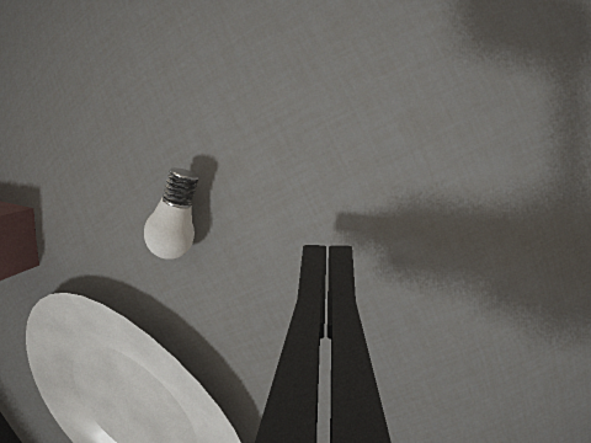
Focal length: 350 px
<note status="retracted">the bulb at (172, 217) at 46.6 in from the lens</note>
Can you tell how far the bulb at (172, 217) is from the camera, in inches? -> Somewhere near 5.6 in.
